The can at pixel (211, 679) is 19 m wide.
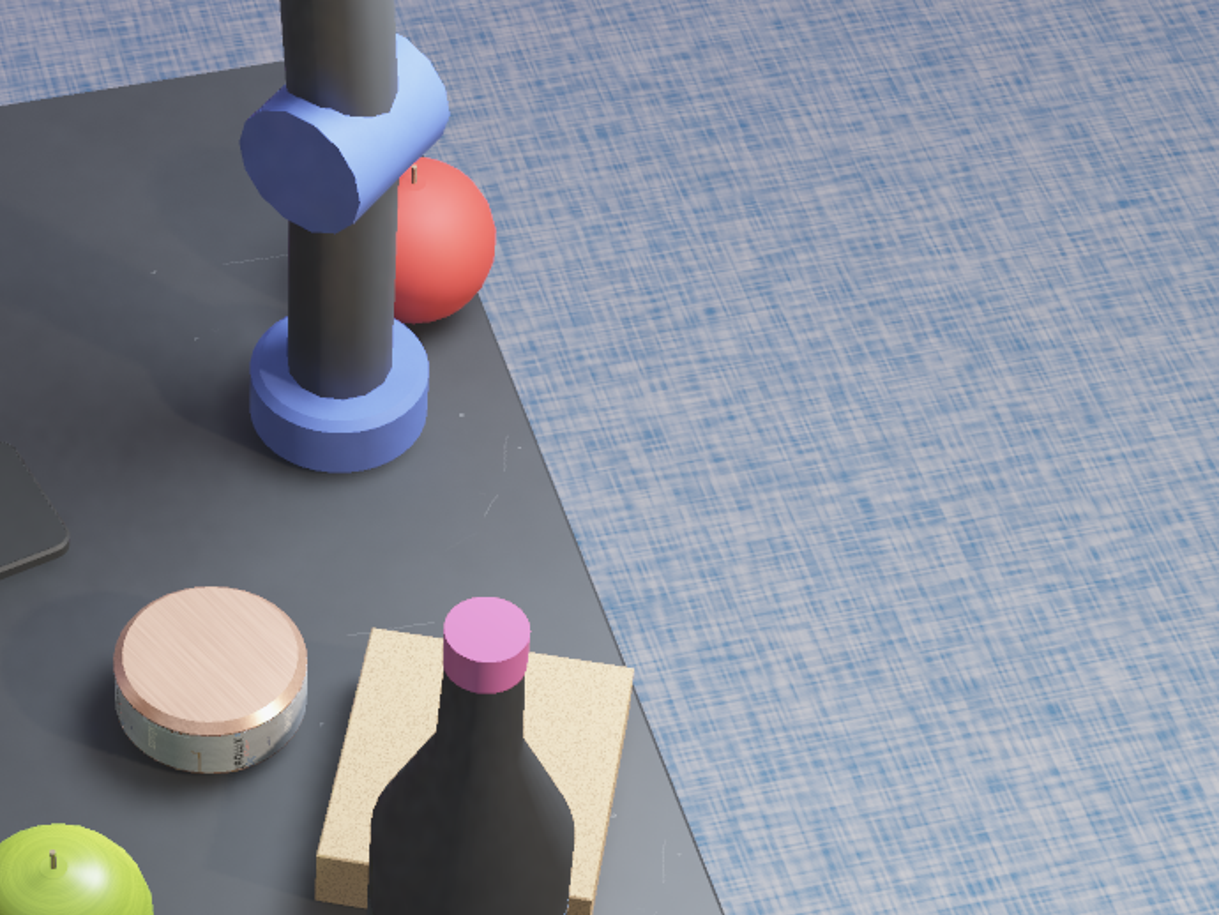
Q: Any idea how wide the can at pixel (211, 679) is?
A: That 19 m doesn't fit this picture. I'd estimate 0.08 m.
